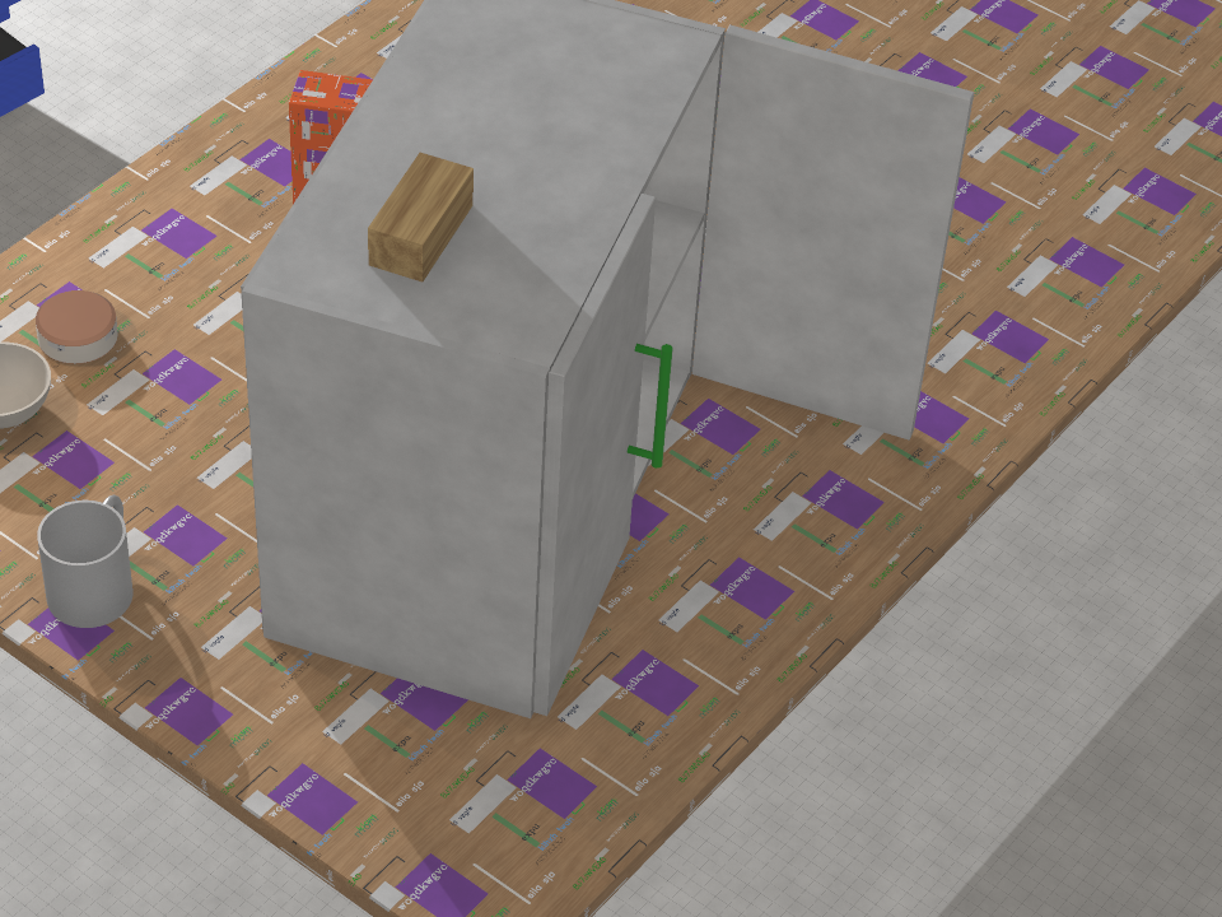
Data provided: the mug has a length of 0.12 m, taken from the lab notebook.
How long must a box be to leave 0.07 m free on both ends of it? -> It works out to 0.26 m.
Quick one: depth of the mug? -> Depth: 2.77 m.
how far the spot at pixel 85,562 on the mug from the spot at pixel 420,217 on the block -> It comes to 0.59 m.
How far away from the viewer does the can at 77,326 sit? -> It's 2.95 m away.
